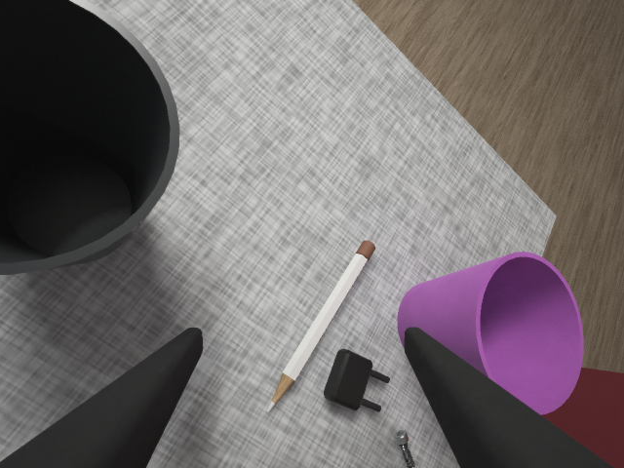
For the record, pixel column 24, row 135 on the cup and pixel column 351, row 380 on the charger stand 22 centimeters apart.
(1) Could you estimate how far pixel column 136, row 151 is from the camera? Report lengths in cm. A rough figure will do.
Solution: It's 17 centimeters away.
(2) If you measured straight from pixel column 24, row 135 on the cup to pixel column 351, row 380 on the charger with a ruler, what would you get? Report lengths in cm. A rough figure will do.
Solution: 22 centimeters
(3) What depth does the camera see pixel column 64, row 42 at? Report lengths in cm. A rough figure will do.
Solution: Depth: 13 centimeters.
